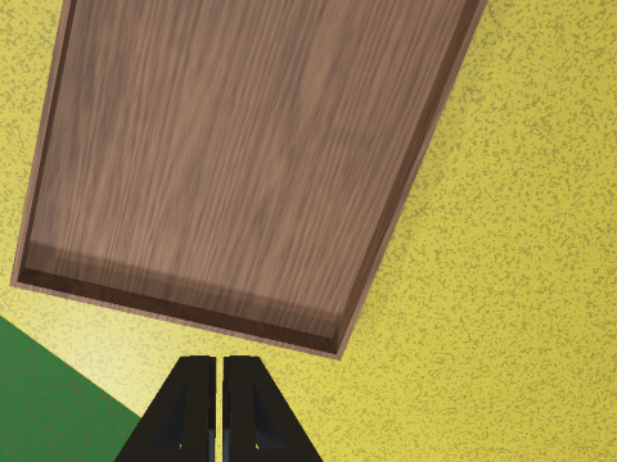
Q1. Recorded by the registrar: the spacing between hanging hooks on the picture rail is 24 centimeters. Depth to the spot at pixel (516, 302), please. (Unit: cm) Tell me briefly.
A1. The range from the camera to the spot at pixel (516, 302) is 44.9 cm.

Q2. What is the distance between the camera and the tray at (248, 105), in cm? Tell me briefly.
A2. The tray at (248, 105) is at a depth of 37.1 cm.

